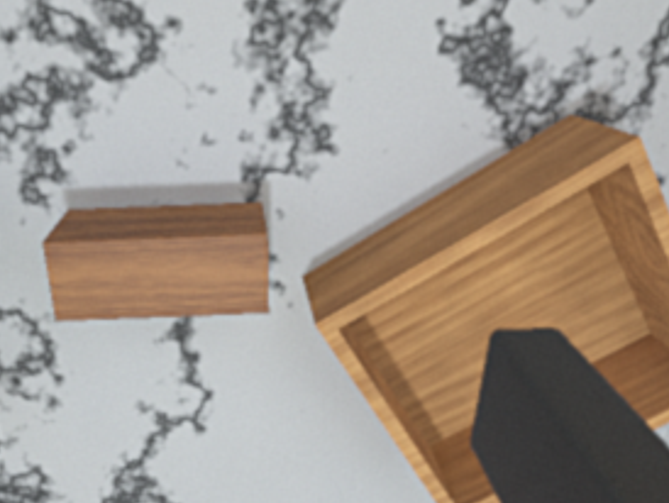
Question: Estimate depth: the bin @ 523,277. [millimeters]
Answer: 391

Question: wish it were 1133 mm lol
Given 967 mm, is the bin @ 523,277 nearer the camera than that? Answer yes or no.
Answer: yes

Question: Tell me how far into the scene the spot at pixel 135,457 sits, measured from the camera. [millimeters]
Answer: 398

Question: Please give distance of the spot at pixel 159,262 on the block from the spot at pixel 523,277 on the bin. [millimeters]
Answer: 208

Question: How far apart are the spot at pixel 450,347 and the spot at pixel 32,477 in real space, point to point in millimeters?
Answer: 276

